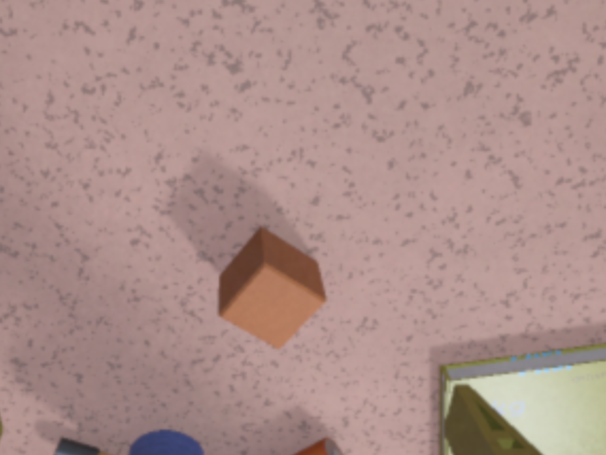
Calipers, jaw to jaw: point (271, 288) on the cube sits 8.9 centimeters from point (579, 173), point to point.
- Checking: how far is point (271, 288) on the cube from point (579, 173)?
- 8.9 centimeters
